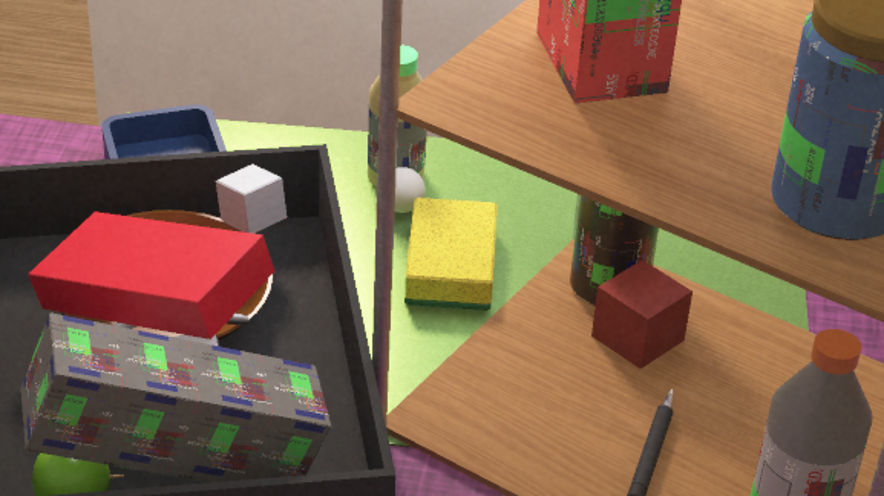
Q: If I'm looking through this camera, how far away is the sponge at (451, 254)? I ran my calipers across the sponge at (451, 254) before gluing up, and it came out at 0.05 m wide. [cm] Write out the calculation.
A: Actual span ≈ 5.0 cm (from the question)
Edge pixels: (409, 250), (493, 256)
Span in the image = √((493 − 409)² + (256 − 250)²) = 84 px
Focal length ≈ 1870 px
Distance = focal length × actual span / span in the image = 1870 × 5.0 / 84 = 111.3 cm
